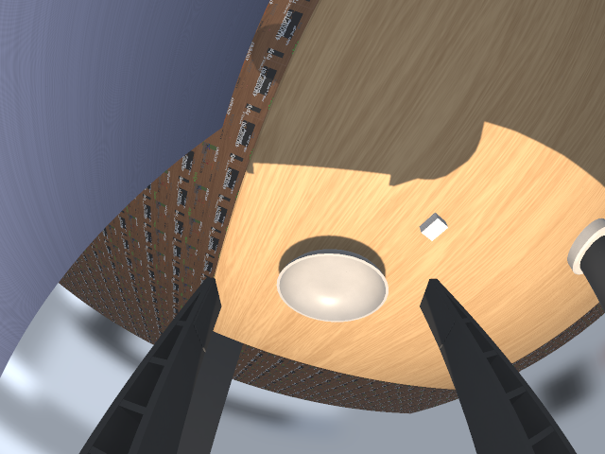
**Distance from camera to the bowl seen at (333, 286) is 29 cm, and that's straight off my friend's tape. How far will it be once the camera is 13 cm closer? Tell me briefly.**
It works out to 16 cm.

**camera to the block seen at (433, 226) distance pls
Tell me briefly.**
The depth is 21 cm.

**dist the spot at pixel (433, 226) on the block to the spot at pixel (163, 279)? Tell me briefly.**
228 cm

